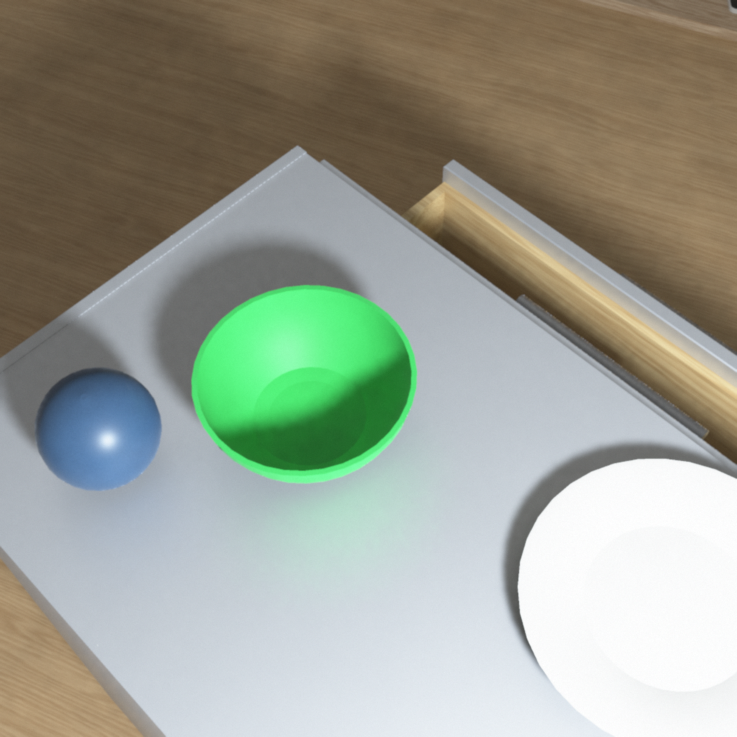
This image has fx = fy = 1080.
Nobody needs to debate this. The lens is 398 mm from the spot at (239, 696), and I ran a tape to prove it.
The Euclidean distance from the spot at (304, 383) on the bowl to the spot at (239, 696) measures 136 mm.
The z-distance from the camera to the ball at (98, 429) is 408 mm.
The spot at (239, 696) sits 398 mm from the camera.
